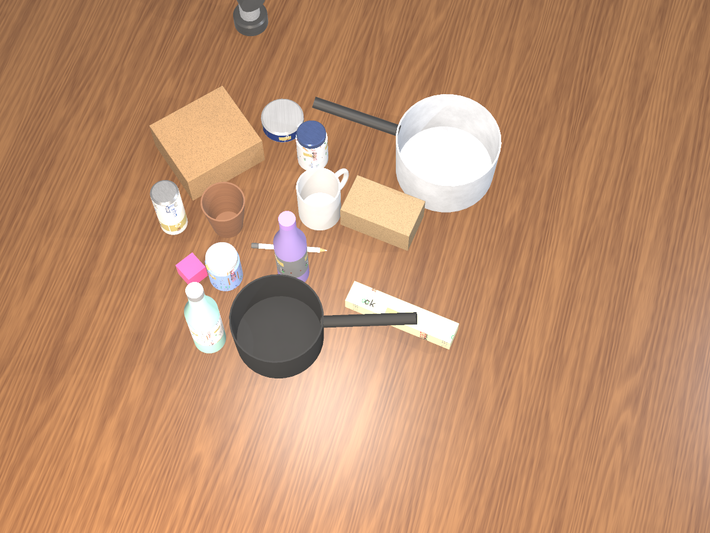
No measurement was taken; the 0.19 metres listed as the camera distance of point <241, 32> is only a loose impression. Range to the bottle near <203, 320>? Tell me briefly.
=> That's 2.07 metres.
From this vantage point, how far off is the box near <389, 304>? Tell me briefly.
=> About 2.21 metres.
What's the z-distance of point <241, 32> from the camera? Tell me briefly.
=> Approximately 2.48 metres.
